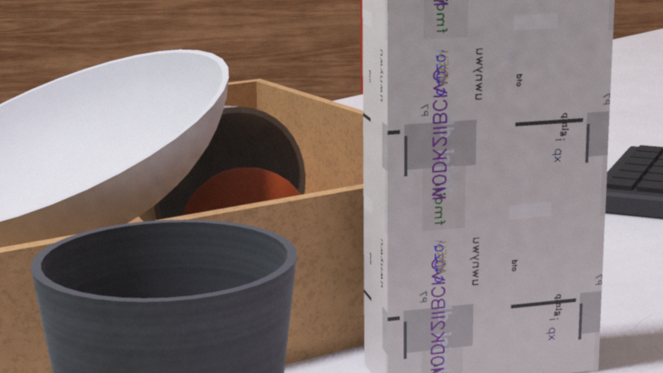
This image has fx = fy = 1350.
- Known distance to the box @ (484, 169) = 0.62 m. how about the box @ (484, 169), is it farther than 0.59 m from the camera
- Yes.
